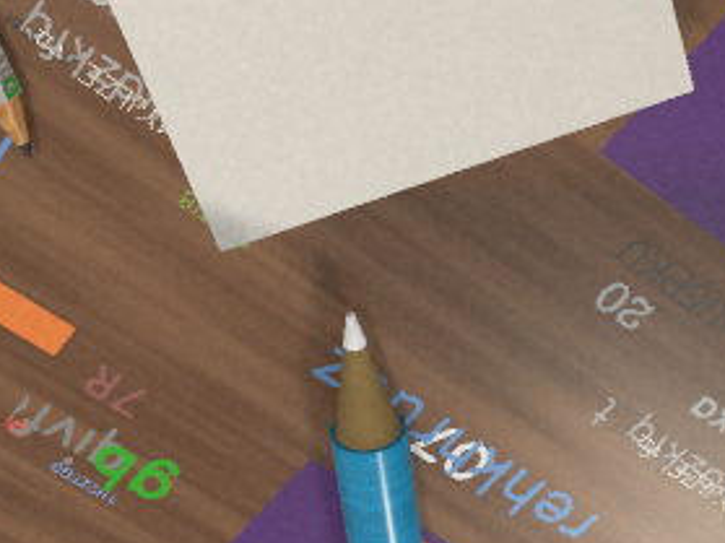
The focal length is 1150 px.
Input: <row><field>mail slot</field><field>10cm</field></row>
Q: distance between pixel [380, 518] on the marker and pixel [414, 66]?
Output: 12.4cm.
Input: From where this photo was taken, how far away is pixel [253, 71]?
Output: 14.4cm.
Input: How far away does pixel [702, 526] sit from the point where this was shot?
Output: 27.3cm.
